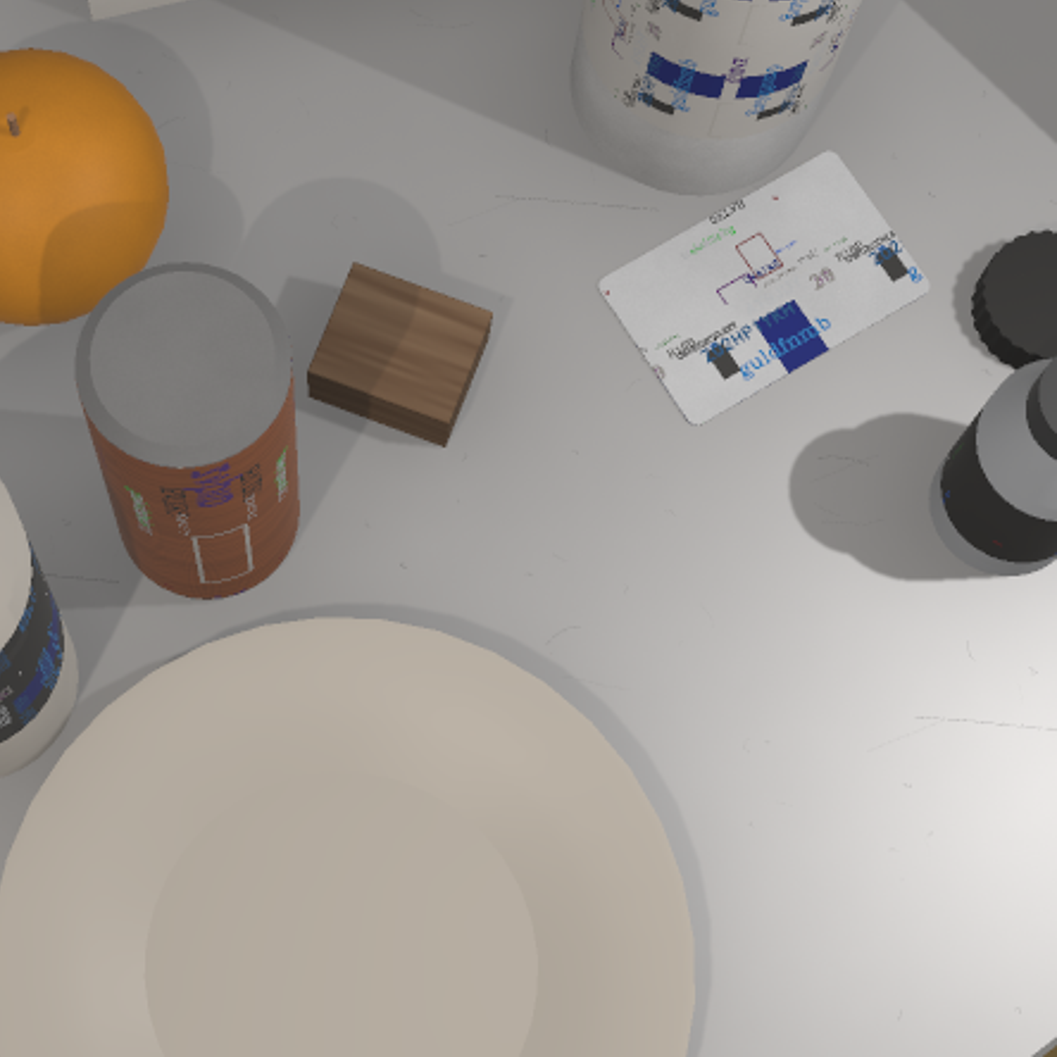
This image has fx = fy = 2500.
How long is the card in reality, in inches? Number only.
3.4
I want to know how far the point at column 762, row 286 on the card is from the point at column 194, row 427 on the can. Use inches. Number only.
9
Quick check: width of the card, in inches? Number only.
2.1
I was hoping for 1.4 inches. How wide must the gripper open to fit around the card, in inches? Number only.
2.1
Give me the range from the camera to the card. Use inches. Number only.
29.5
